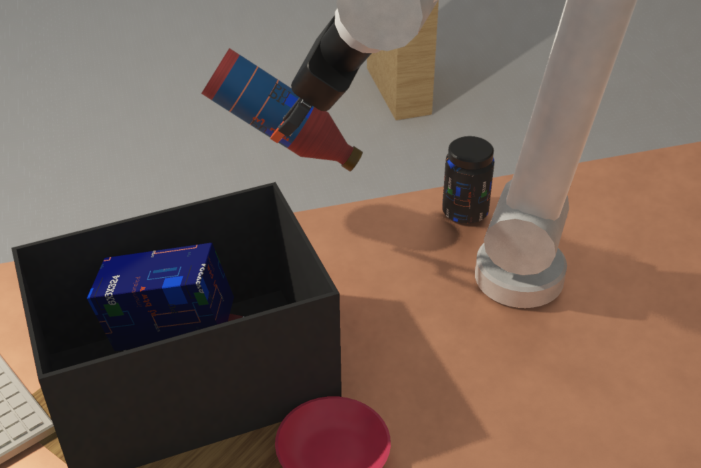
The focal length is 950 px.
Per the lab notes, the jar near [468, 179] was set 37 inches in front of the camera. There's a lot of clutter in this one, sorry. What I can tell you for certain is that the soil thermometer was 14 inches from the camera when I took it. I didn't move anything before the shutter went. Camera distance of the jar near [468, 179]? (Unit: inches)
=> You said it's 37 inches.
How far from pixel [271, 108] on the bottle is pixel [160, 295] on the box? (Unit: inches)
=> Straight line: 8.6 inches.
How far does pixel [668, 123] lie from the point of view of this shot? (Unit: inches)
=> 93.4 inches from the camera.
